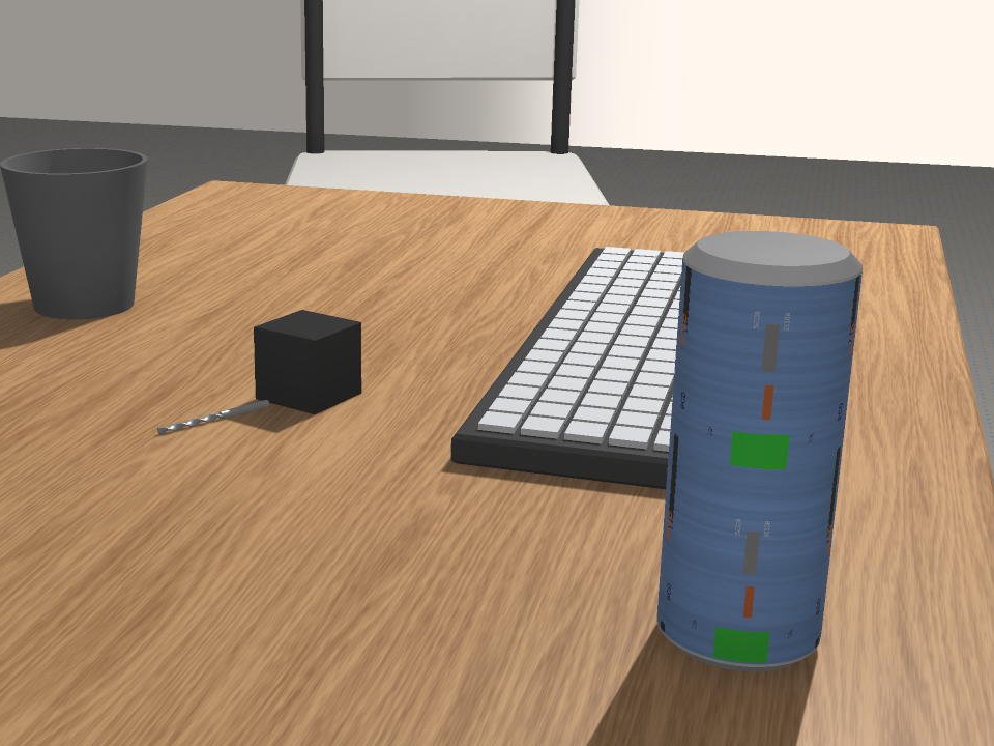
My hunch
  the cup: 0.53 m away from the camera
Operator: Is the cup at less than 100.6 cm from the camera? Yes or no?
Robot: Yes
